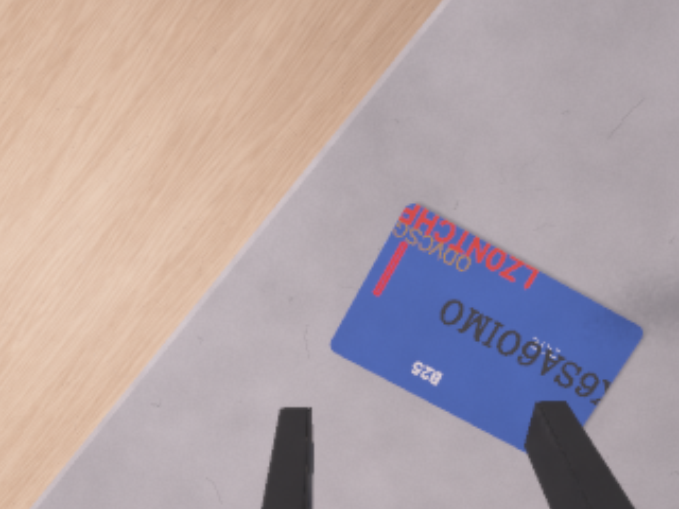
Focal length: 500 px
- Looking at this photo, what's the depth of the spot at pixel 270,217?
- 16 cm
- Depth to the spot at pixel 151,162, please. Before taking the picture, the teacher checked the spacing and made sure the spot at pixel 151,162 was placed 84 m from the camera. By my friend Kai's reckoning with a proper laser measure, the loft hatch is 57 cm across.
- That 84 m doesn't fit this picture. I'd estimate 84 cm.
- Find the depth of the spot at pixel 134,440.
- 17 cm
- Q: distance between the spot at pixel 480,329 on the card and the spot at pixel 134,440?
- 12 cm
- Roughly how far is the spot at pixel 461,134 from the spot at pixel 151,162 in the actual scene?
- 78 cm
